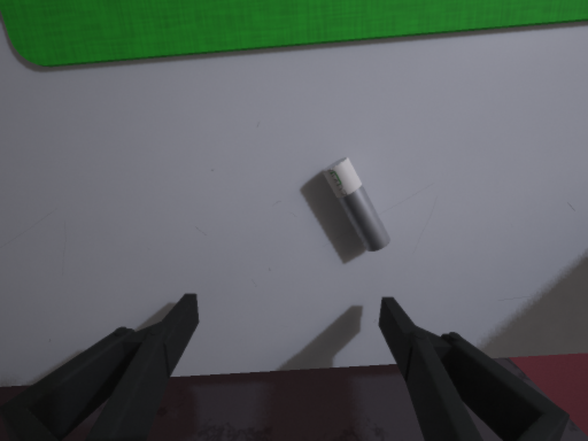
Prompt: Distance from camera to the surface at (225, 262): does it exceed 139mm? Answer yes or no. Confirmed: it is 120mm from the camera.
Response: No.

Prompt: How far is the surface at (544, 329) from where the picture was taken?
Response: 130mm.

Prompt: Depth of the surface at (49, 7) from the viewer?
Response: 92mm.

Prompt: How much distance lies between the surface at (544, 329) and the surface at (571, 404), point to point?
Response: 1147mm.

